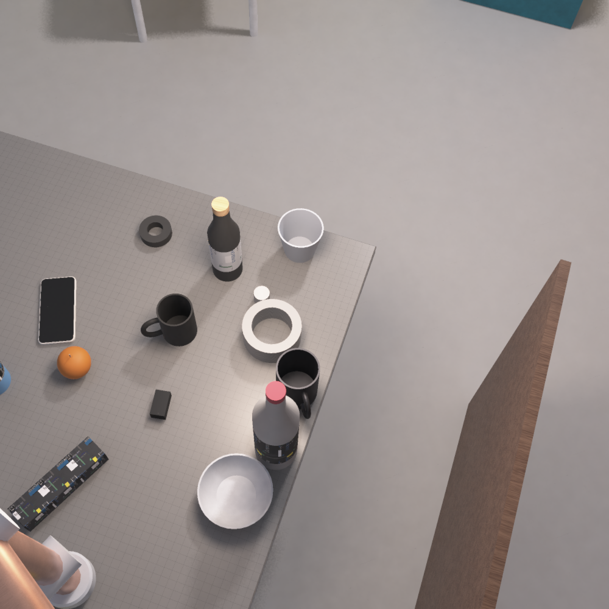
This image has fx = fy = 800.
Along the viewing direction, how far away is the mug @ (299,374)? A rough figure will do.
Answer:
Approx. 150cm.
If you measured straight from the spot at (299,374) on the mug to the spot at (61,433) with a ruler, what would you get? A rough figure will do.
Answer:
Approx. 44cm.
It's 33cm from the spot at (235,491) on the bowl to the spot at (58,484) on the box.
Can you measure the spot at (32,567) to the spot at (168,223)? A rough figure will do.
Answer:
Approx. 88cm.
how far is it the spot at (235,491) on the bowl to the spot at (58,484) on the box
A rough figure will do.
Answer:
33cm.
